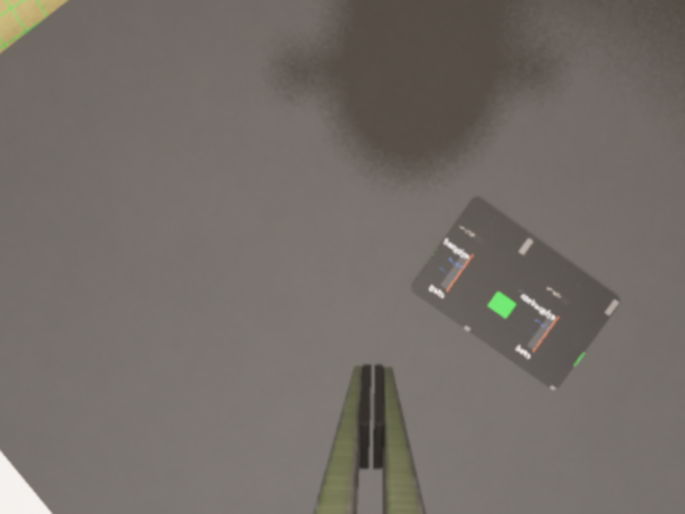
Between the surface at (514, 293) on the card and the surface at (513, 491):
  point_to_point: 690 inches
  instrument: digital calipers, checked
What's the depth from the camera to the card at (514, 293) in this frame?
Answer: 8.6 inches
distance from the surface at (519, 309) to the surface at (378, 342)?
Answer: 2.7 inches
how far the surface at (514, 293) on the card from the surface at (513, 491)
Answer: I think there's been a mix-up: it looks like 3.8 inches, not 690 inches.
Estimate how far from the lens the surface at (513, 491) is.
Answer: 8.9 inches
